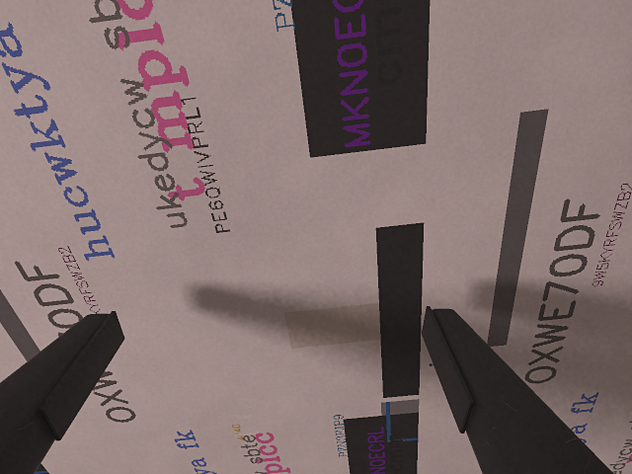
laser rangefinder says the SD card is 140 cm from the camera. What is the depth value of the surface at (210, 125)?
8.2 cm
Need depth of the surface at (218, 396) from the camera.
12.5 cm
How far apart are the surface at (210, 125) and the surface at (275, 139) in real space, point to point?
1.5 cm
